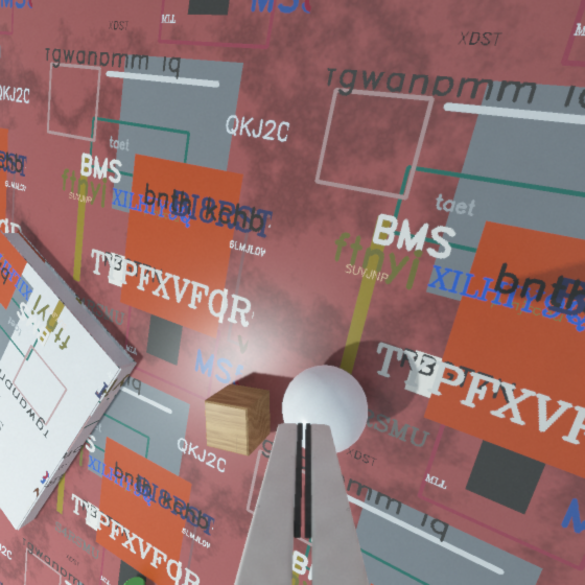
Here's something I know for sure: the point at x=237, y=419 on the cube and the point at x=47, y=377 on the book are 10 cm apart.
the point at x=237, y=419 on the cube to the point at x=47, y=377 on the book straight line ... 10 cm
